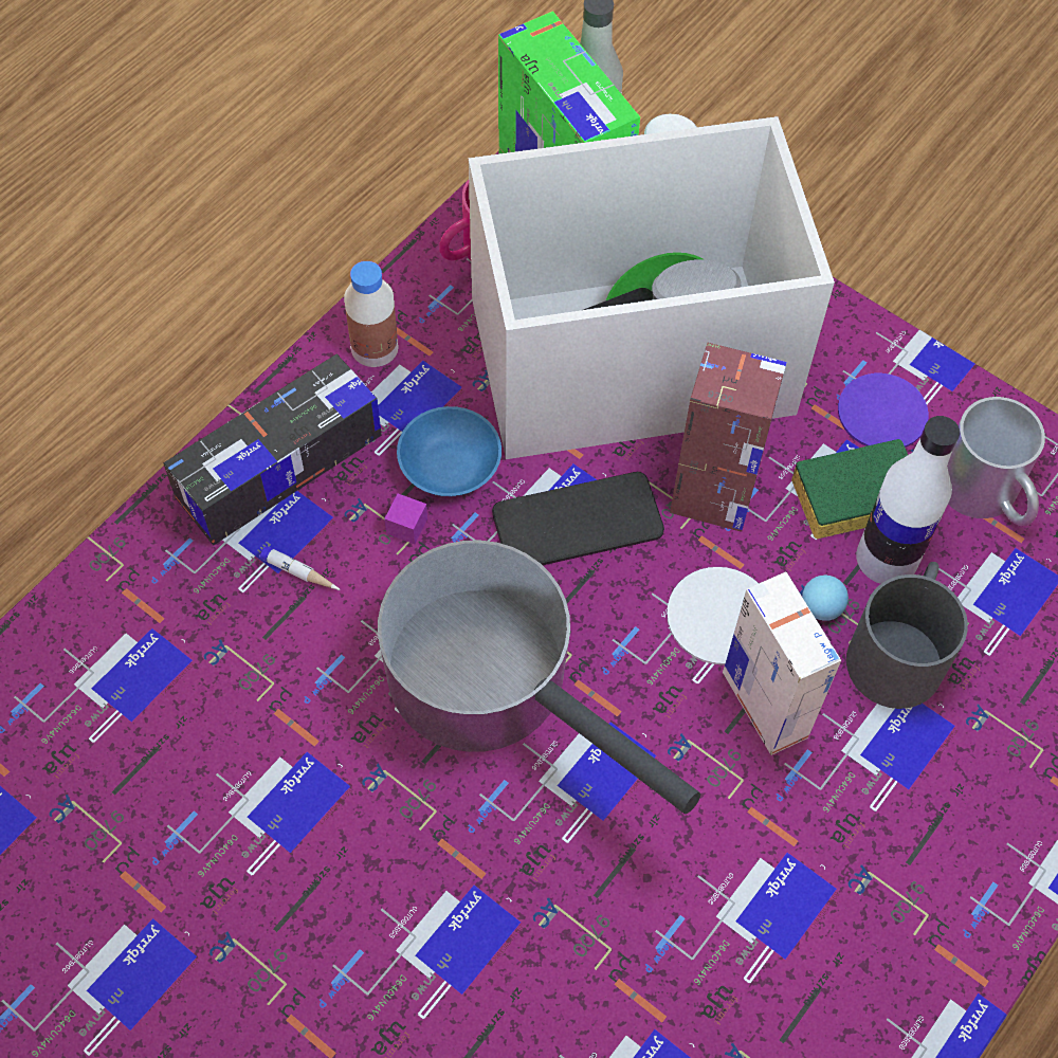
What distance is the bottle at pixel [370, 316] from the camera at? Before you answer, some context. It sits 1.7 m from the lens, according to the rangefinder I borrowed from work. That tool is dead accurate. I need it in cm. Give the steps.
Depth ≈ 170.0 cm (your figure)
So the depth is 170.0 cm.
